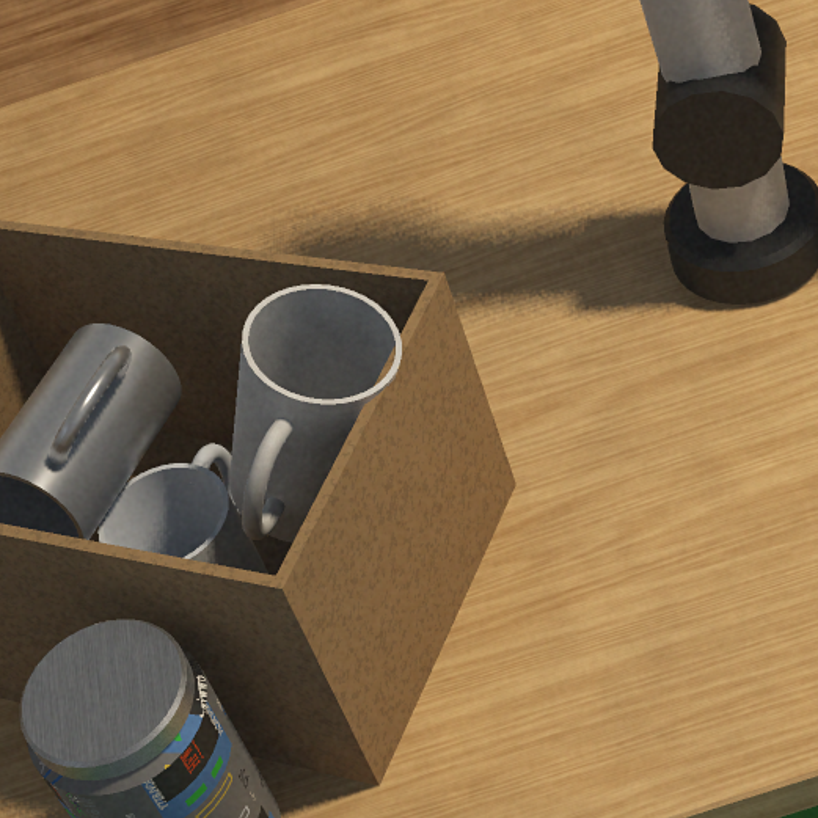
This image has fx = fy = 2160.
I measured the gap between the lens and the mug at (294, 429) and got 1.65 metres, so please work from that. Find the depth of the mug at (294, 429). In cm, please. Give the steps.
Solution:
Depth ≈ 165.0 cm (given)
Answer: 165.0 cm
